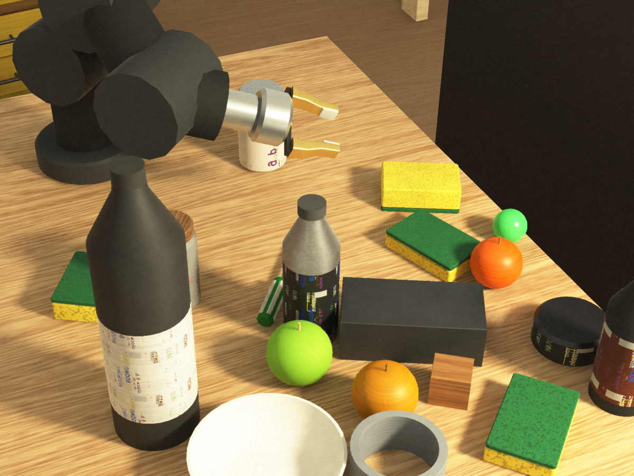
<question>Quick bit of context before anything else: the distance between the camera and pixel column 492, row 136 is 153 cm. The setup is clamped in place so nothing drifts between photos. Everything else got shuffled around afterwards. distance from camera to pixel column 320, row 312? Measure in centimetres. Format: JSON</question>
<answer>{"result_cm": 94}</answer>
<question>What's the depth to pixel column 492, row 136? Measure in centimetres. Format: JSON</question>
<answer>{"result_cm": 153}</answer>
